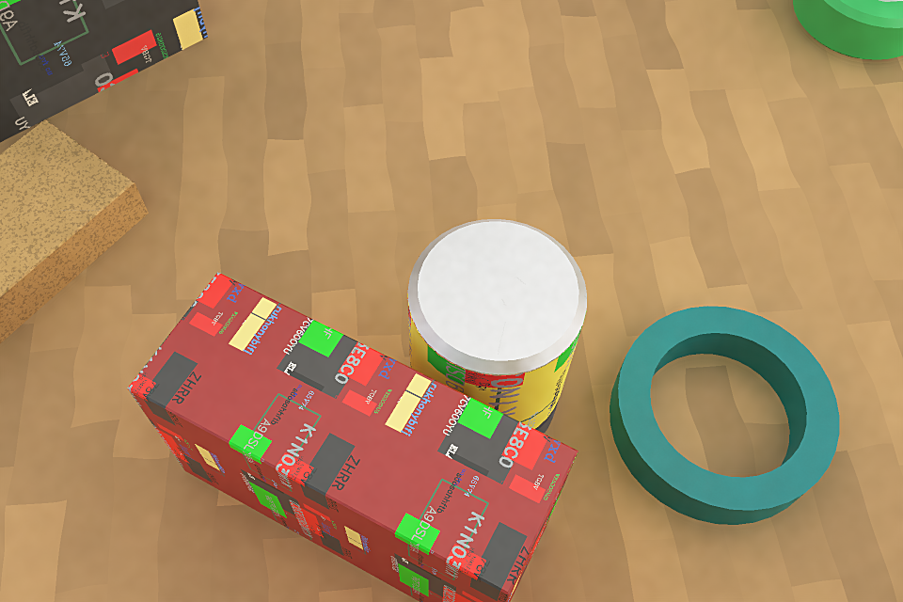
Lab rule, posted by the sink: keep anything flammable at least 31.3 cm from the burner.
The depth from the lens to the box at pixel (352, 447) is 34.5 cm.
